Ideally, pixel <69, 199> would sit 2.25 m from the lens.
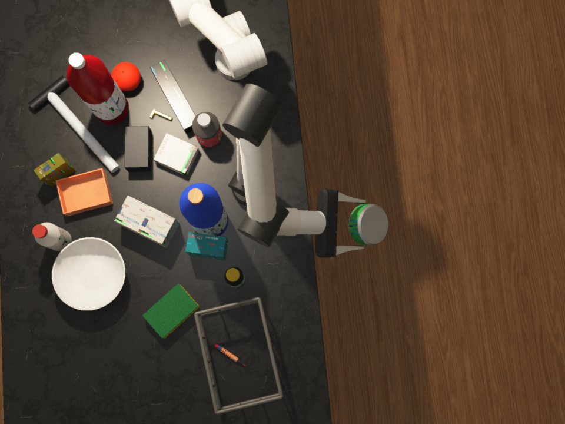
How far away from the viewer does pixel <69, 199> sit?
The depth of pixel <69, 199> is 1.7 m.

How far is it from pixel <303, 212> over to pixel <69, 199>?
The straight-line distance between pixel <303, 212> and pixel <69, 199> is 0.69 m.

